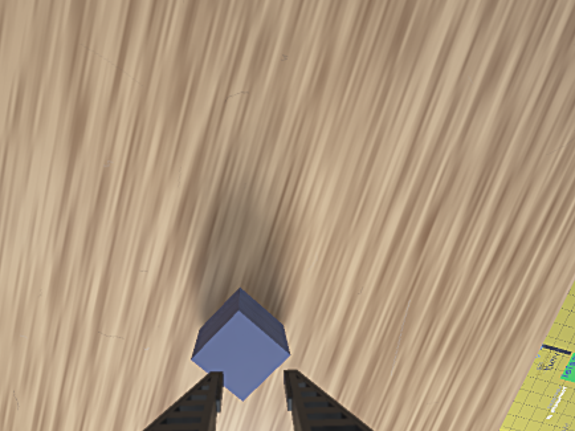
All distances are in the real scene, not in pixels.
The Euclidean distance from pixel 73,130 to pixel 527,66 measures 246 millimetres.
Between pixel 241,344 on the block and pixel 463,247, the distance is 143 millimetres.
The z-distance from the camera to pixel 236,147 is 202 millimetres.
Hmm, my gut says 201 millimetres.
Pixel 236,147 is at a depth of 202 millimetres.
